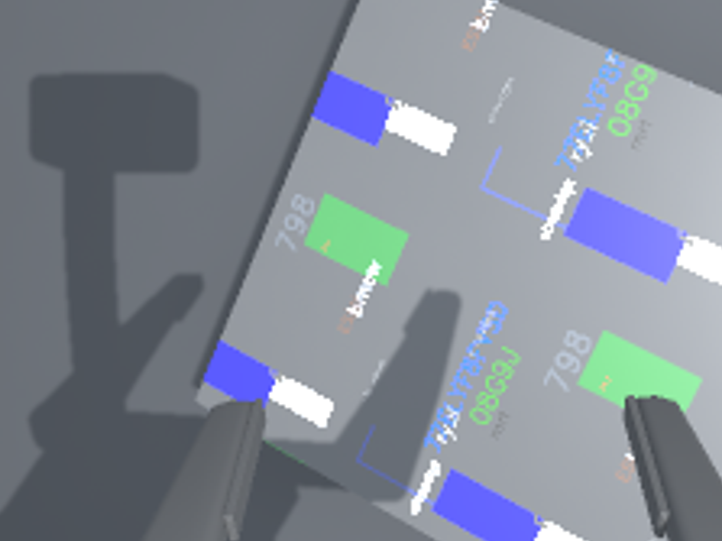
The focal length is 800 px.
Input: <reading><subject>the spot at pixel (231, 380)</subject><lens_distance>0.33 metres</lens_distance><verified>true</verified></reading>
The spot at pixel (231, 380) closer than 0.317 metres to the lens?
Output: Nope
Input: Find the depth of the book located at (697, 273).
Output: 0.265 metres
